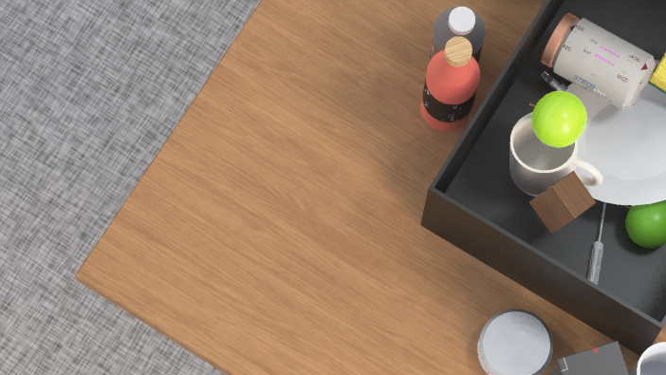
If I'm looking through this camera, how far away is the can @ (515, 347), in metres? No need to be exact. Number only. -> 3.4
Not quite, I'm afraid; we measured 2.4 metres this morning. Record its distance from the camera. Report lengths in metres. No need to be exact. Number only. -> 2.4
